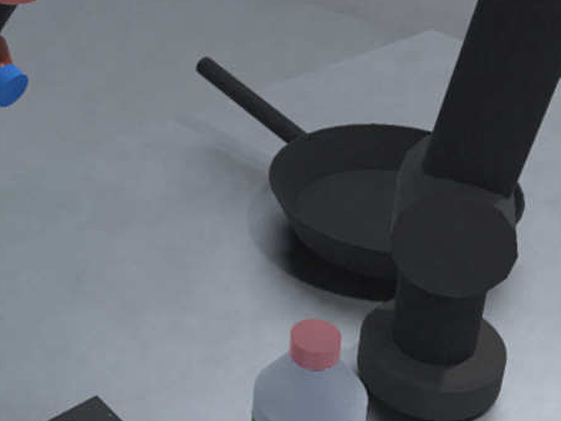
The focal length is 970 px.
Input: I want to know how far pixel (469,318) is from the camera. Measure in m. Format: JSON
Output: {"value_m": 0.717}
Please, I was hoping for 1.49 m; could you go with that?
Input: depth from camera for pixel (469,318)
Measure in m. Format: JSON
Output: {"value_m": 0.717}
